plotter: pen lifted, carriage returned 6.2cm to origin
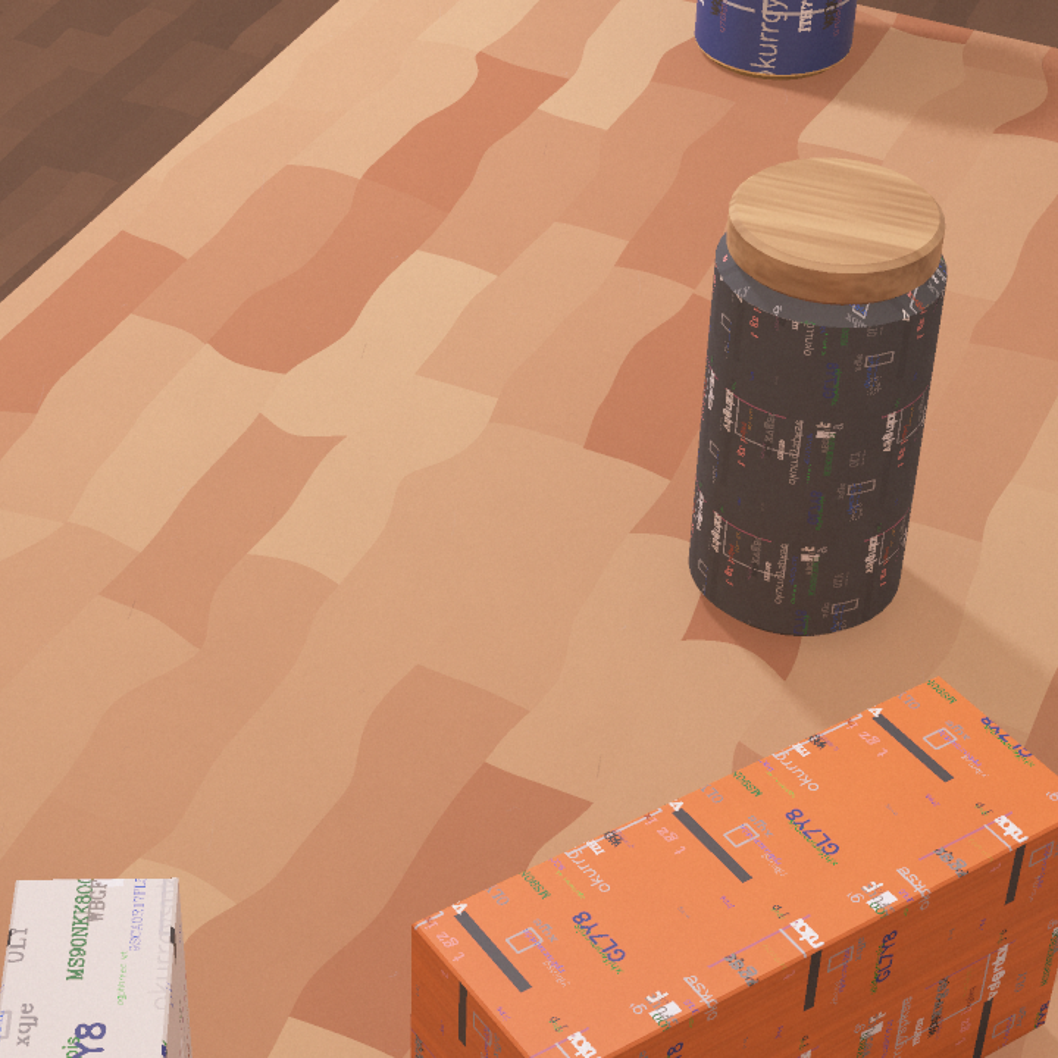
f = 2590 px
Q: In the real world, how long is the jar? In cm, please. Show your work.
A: Depth ≈ 86.1 cm
Opposite edges: (794, 636), (842, 159)
Span in the image = √((842 - 794)² + (636 - 159)²) = 479 px
True span = depth · span in the image / focal length = 86.1 · 479 / 2590 = 15.9 cm
